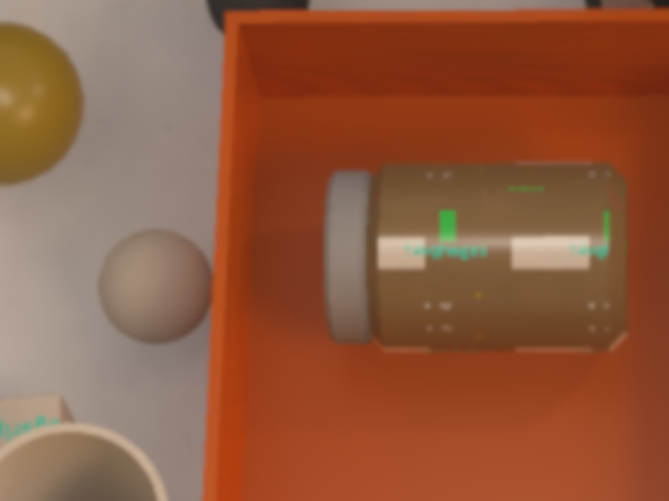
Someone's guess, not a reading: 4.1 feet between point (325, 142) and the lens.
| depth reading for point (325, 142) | 4.6 feet |
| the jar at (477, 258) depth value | 4.3 feet |
